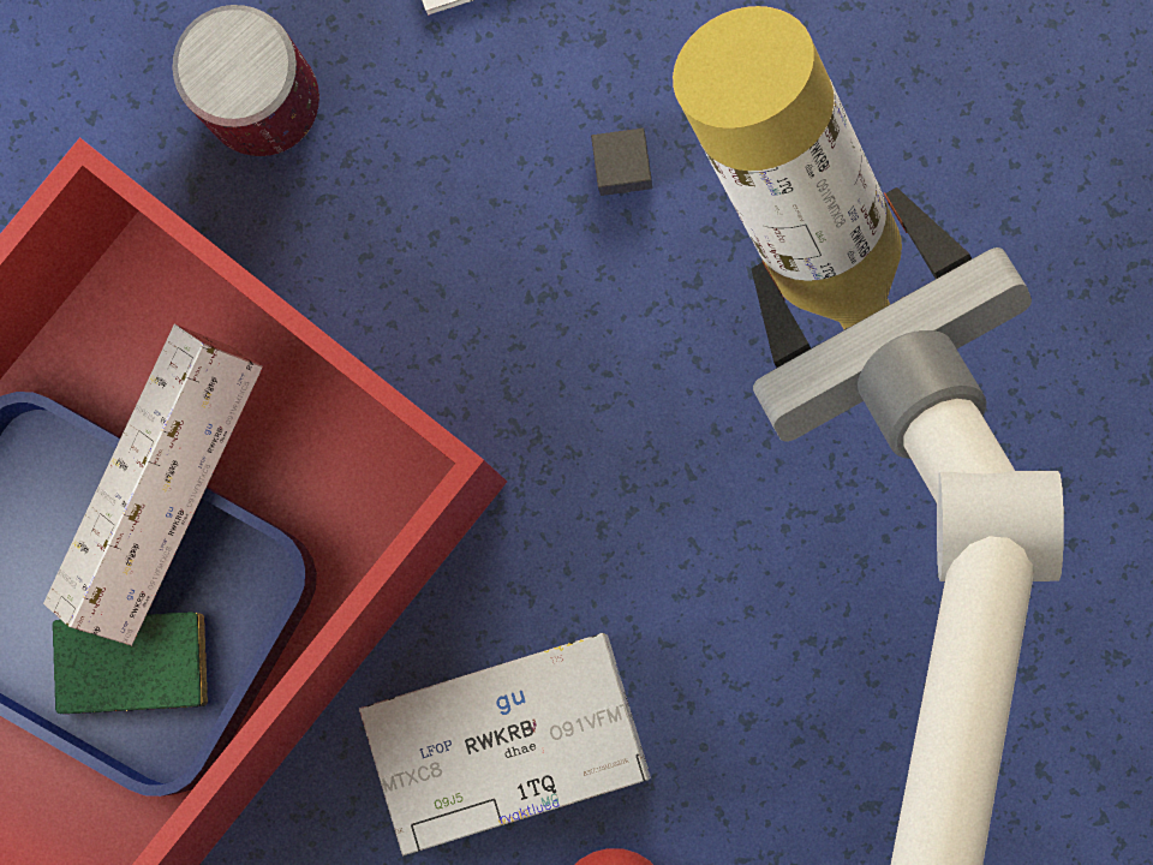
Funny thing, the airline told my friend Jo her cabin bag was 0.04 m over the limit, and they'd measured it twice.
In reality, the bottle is 0.07 m wide.
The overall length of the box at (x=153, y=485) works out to 0.19 m.
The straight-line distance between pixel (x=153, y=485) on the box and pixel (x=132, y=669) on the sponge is 0.13 m.
